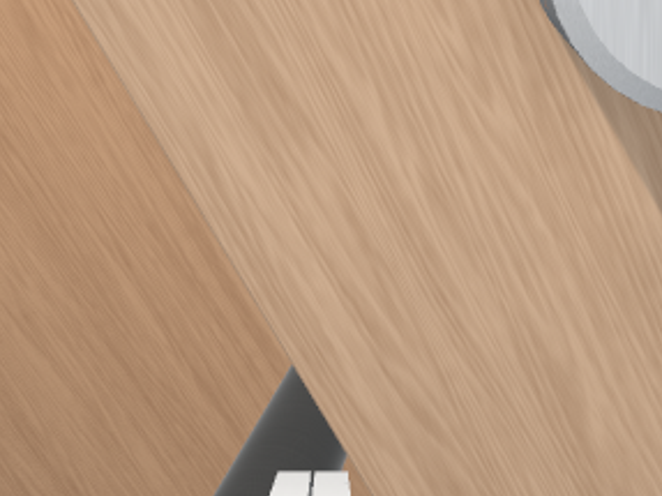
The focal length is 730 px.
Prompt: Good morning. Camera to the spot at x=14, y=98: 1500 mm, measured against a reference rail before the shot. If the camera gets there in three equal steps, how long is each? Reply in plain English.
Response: That comes to 500 mm.

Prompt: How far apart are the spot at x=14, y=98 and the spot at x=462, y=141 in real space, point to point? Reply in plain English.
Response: 1397 mm

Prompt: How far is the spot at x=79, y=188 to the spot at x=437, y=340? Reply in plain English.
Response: I get 1333 mm.

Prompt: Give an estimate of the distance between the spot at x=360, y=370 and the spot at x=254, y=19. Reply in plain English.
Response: Straight line: 163 mm.

